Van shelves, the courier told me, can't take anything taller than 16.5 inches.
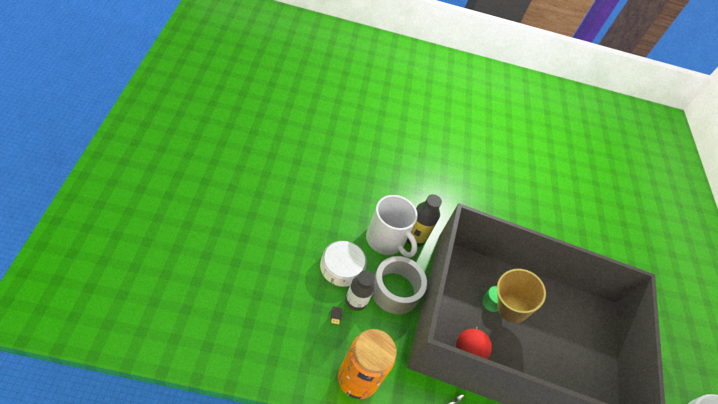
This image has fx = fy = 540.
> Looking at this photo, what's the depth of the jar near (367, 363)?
Approximately 31.2 inches
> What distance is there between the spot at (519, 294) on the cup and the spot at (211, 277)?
Approximately 22.6 inches
